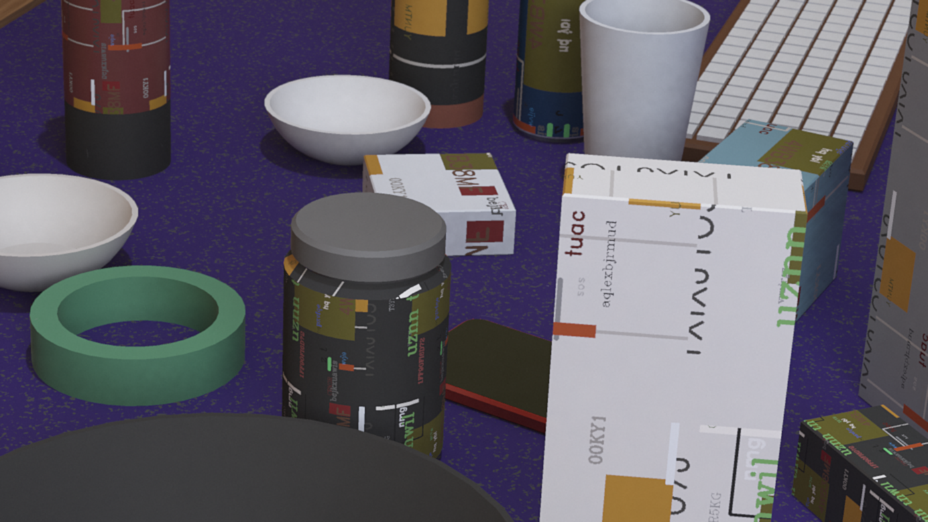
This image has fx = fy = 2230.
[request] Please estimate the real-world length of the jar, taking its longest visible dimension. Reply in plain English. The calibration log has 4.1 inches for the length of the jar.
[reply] The span of the jar along its longest direction is 4.1 inches.
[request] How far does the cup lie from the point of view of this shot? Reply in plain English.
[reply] Seen from the camera, the cup lies at a depth of 48.2 inches.
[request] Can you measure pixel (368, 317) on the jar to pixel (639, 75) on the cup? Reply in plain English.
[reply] Going straight from pixel (368, 317) on the jar to pixel (639, 75) on the cup covers 13.6 inches.
